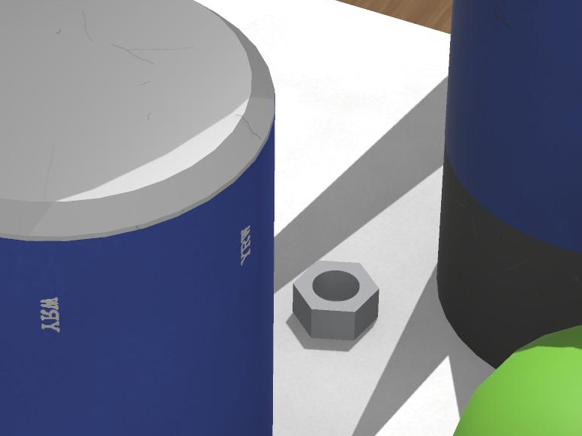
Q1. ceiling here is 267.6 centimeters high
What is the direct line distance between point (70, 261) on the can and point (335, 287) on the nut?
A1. 15 centimeters

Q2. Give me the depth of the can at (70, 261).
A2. 43.3 centimeters

